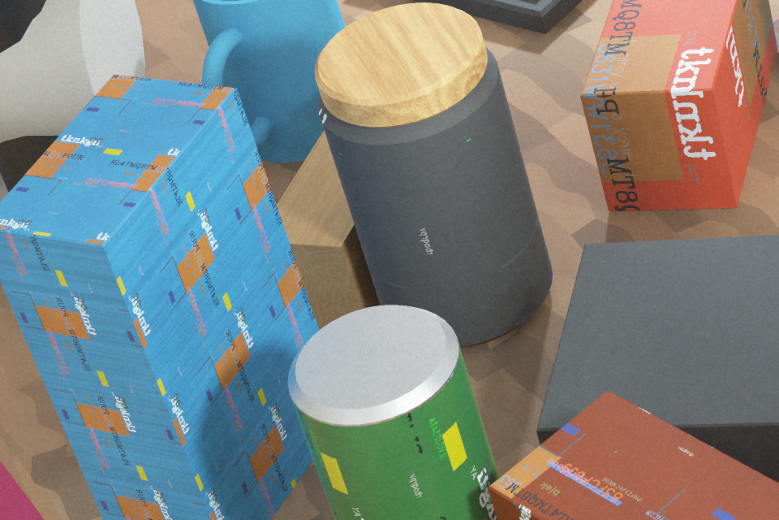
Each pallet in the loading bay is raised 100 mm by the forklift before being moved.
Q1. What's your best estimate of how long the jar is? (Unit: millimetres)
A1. 152 mm

